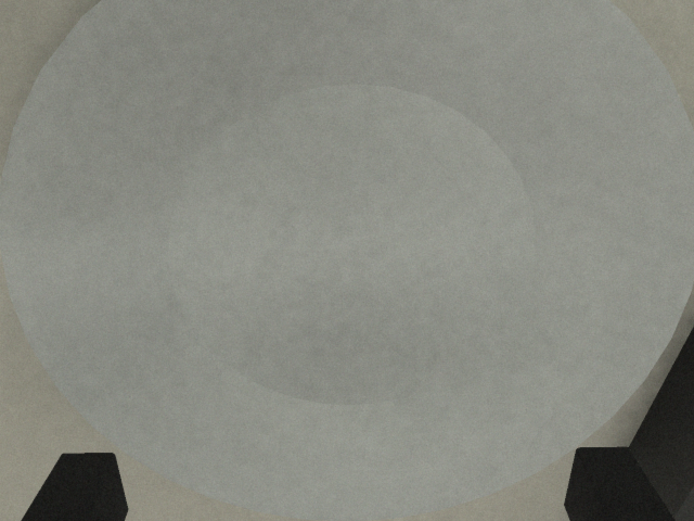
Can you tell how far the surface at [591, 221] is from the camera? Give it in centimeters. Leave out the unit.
20.1
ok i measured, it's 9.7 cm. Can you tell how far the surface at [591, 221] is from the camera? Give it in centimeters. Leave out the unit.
9.7
